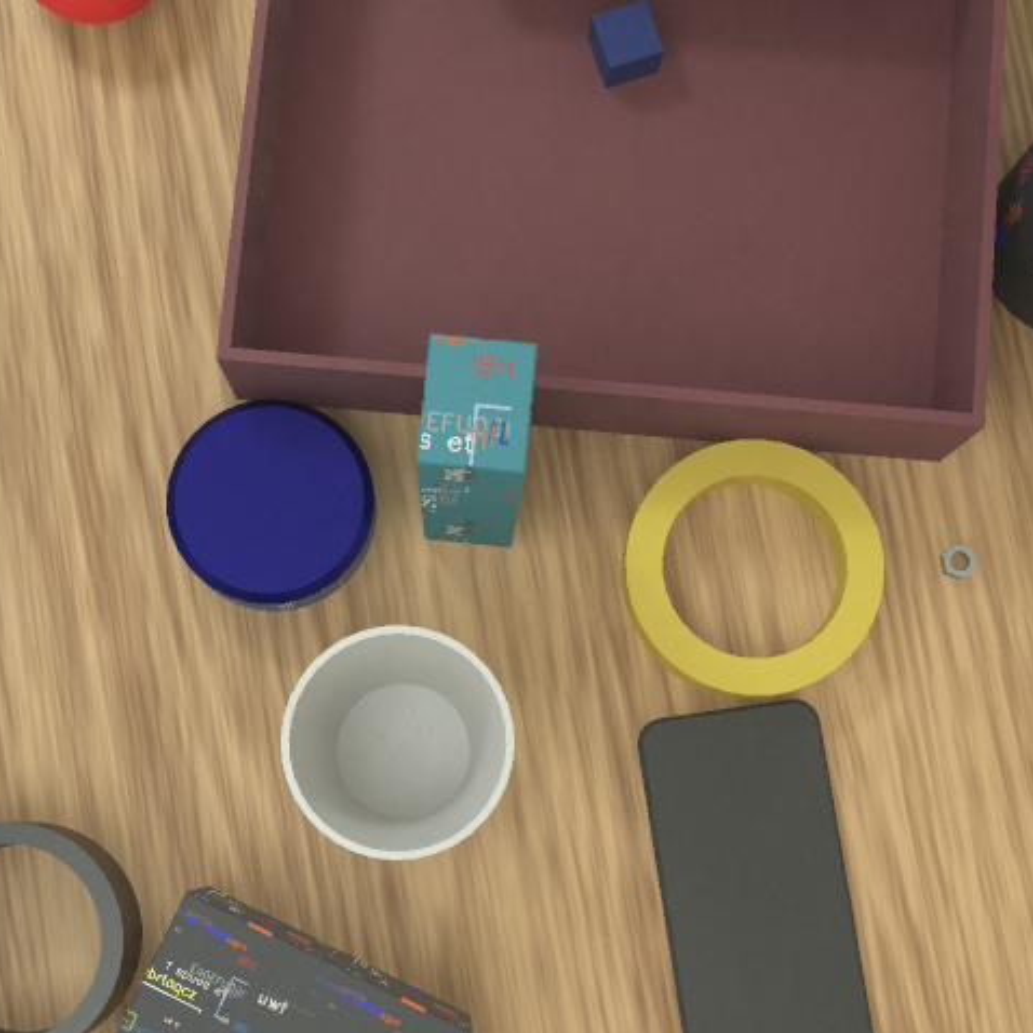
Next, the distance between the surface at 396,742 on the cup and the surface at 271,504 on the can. 11.2 cm
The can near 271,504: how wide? 8.4 cm
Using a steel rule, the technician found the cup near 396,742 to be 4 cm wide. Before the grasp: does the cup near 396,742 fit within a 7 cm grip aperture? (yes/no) yes
